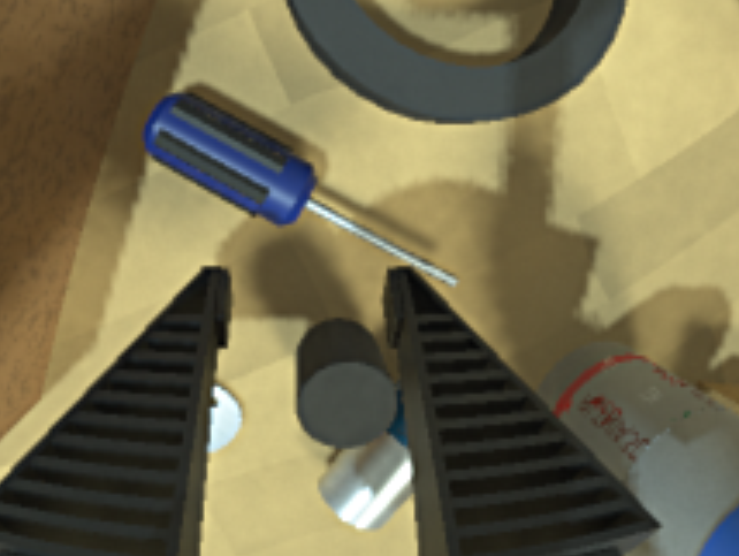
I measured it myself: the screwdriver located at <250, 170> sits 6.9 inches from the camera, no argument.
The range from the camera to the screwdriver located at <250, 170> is 6.9 inches.
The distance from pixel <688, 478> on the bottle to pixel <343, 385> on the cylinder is 4.2 inches.
